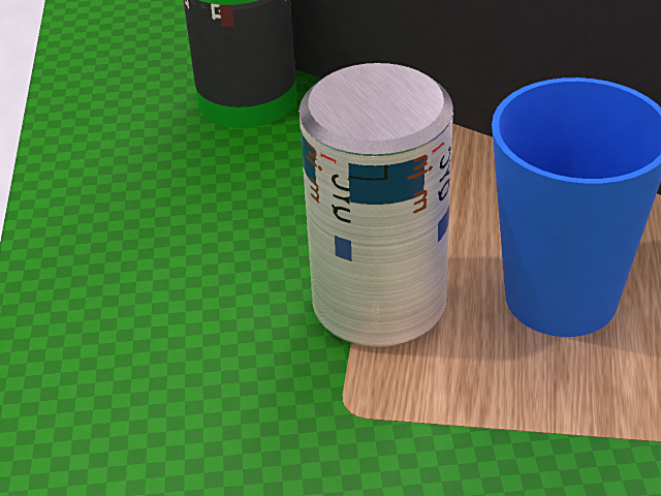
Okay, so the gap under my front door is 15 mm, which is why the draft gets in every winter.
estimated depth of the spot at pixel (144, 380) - 552 mm
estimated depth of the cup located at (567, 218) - 502 mm
